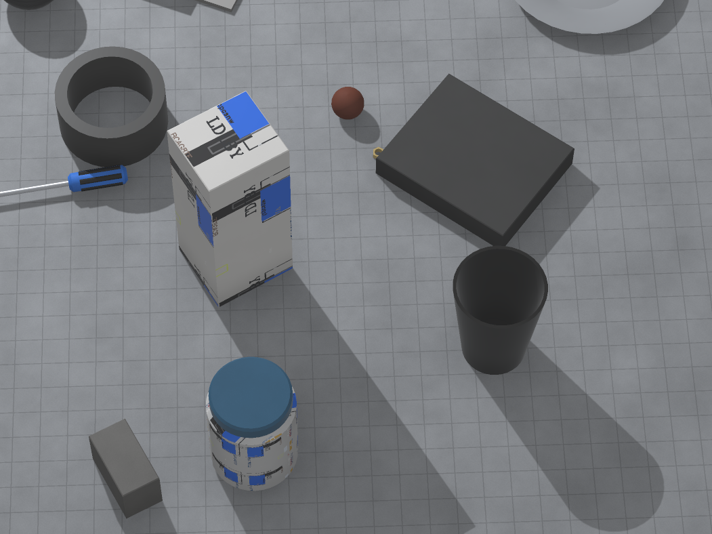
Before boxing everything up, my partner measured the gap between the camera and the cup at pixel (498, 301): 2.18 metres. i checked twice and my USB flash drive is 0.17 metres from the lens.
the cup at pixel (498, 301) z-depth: 2.18 metres
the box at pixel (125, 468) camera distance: 2.08 metres
